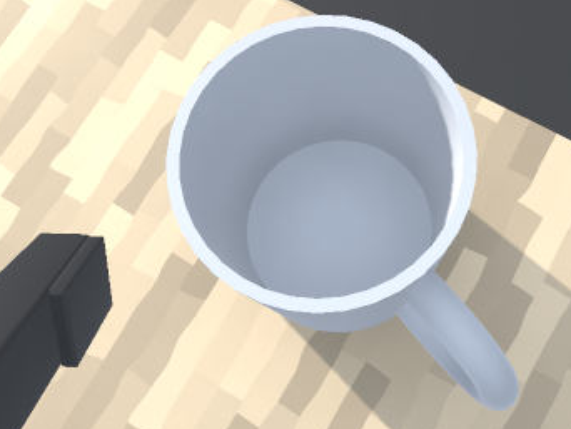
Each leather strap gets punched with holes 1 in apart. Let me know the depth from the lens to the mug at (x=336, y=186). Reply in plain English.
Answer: Estimated at 9.1 in.
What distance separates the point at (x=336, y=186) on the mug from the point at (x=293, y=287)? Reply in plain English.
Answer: That's roughly 1.5 in.
